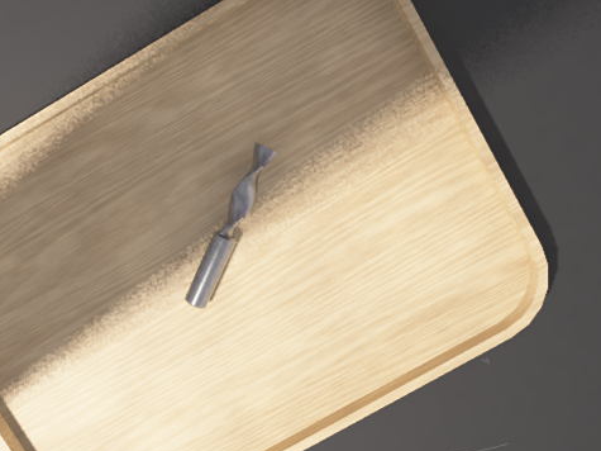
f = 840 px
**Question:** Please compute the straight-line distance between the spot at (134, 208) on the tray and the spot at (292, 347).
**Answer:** 108 mm.

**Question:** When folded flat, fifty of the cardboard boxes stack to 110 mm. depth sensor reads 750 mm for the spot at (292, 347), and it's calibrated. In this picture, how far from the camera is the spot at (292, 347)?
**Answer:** 750 mm.

